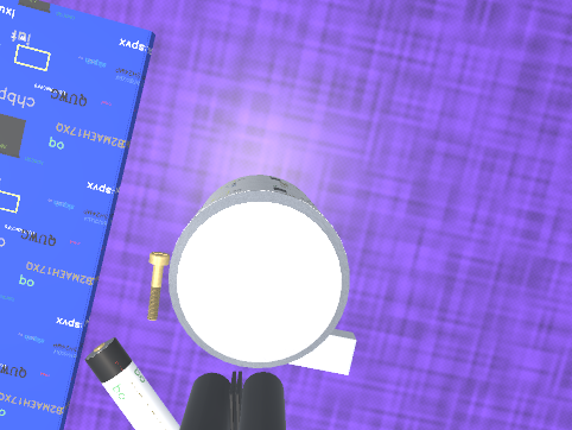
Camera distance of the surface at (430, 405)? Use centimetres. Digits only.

37

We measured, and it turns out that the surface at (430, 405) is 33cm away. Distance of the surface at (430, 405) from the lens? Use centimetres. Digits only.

33

